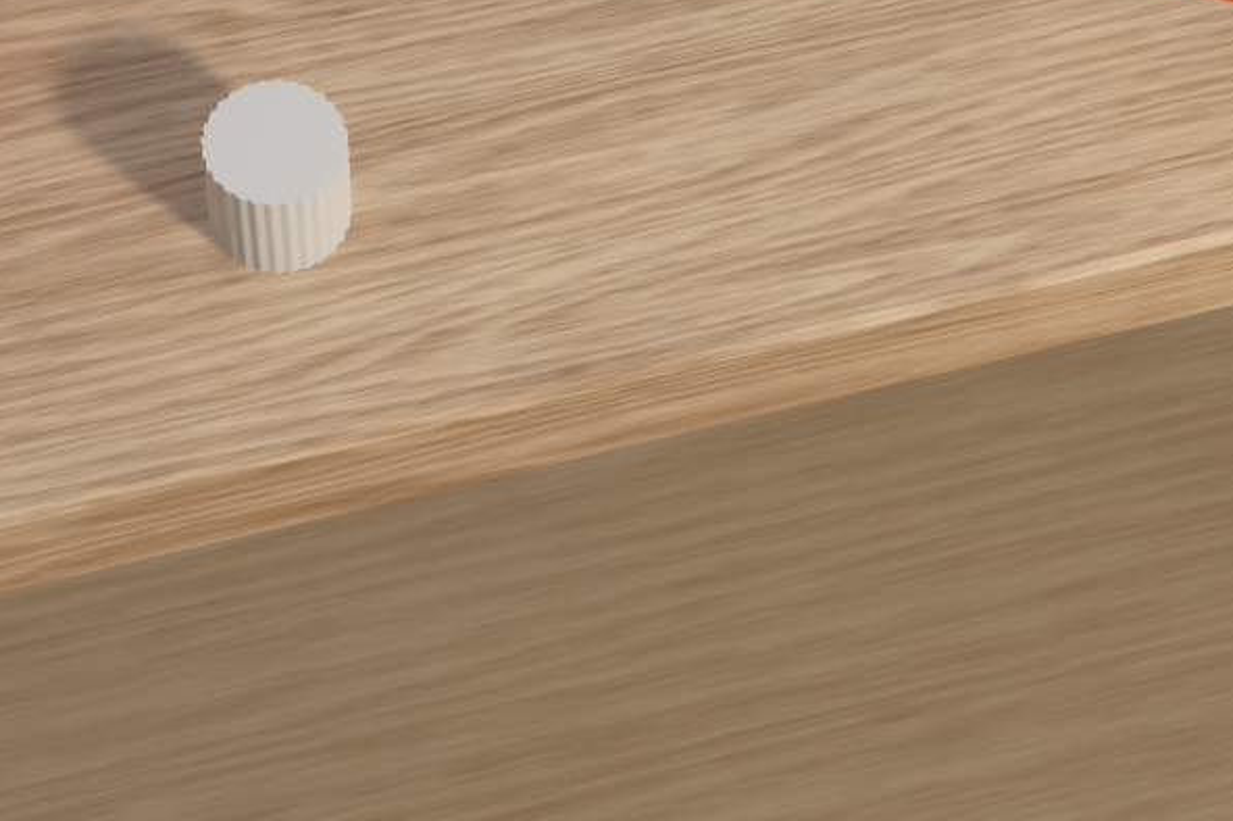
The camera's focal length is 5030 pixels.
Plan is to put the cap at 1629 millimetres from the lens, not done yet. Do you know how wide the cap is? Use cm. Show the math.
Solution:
Distance ≈ 94.2 cm
Endpoints: (206, 180), (349, 172)
Size in the image = √((349 - 206)² + (180 - 172)²) = 143 px
Actual size = distance · size in the image / focal length = 94.2 · 143 / 5030 = 2.7 cm
